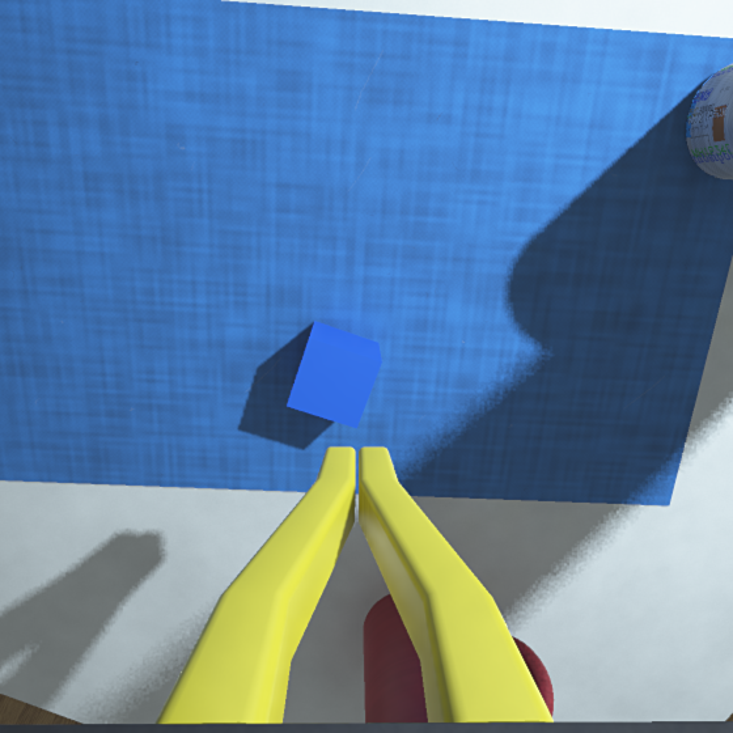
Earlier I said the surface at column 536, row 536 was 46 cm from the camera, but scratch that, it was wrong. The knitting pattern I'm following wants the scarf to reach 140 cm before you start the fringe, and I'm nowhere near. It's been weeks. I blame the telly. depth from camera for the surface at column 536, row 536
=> 34 cm
